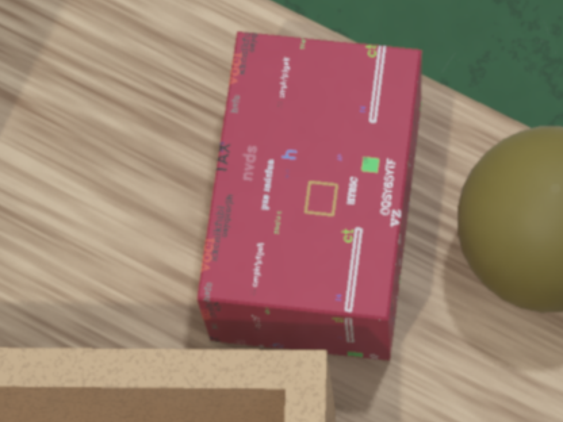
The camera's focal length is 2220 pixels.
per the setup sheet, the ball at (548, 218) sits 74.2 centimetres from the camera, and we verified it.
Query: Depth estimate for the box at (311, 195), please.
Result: 76 centimetres
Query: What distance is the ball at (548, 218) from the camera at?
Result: 74.2 centimetres
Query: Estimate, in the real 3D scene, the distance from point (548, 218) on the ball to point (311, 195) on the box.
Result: 8.1 centimetres
